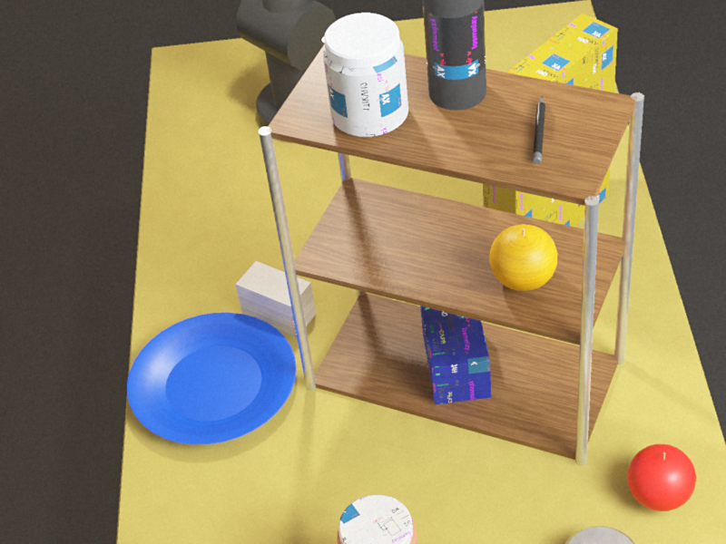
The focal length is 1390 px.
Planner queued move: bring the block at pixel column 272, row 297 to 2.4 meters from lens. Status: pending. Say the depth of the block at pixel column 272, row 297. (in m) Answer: 1.8 meters
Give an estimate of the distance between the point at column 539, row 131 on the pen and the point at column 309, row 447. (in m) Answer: 0.5 meters
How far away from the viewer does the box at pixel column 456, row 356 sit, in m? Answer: 1.6 meters
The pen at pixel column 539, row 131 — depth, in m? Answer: 1.4 meters
